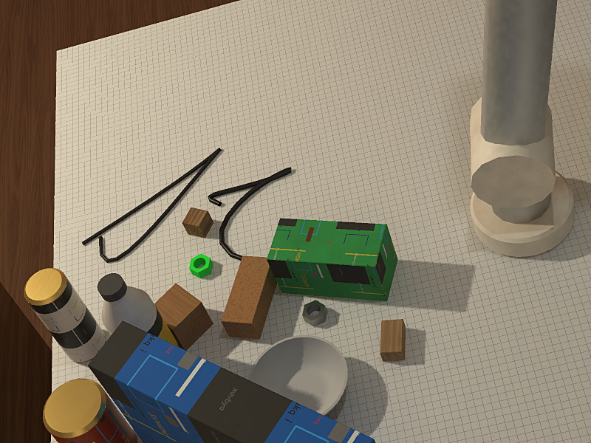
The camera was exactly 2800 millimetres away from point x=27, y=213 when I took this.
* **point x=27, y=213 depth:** 2800 millimetres.
